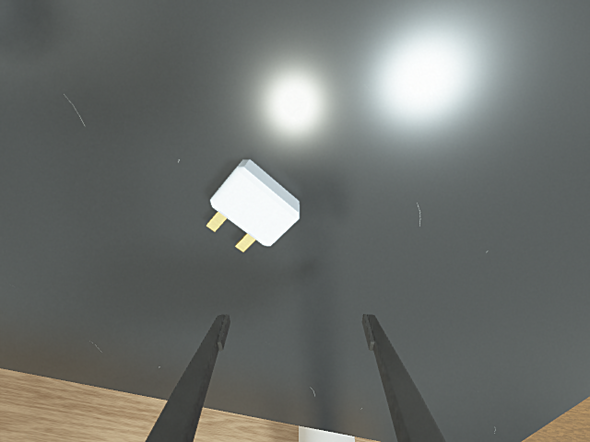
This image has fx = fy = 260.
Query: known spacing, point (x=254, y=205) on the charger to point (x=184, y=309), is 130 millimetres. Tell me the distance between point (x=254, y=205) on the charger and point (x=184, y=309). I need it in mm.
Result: 130
